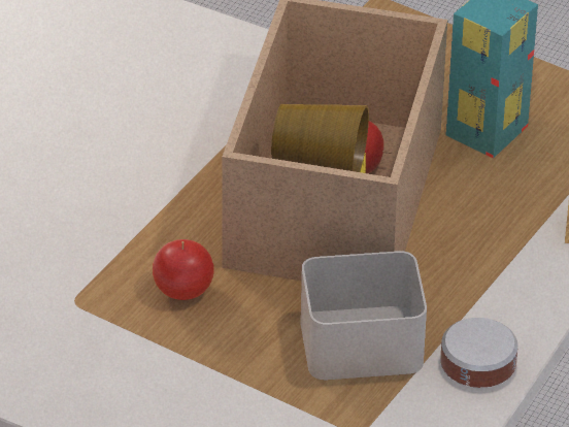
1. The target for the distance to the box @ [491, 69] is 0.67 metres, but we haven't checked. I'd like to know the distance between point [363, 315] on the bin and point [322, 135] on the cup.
0.21 metres
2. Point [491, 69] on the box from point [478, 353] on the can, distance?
0.39 metres
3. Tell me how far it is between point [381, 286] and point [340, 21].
0.36 metres
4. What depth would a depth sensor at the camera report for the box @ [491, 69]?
3.83 metres
